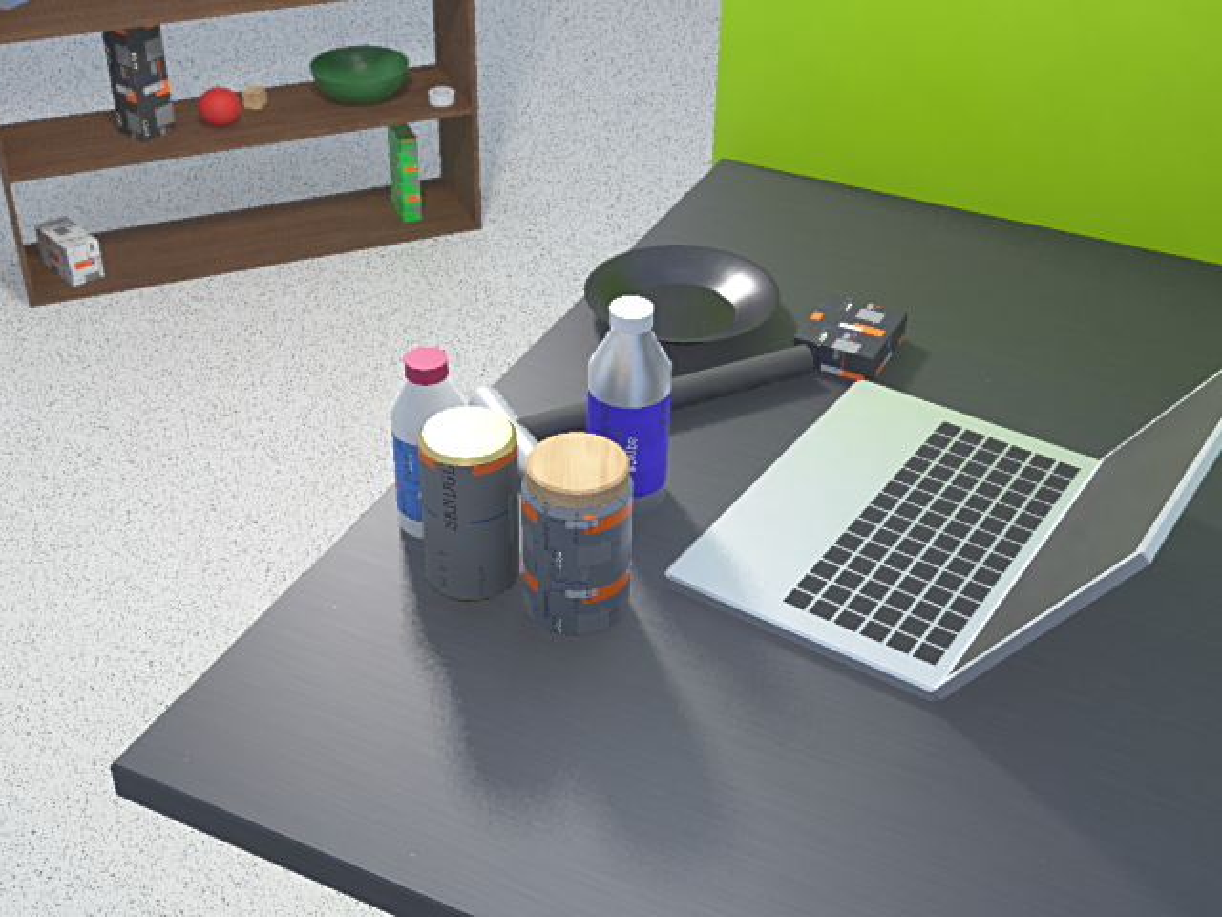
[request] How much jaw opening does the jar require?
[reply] Approx. 0.07 meters
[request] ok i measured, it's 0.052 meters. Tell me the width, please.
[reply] 0.052 meters
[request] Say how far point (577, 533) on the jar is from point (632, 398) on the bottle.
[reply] Approx. 0.107 meters
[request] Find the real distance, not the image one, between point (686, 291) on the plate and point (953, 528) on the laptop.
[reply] Approx. 0.292 meters
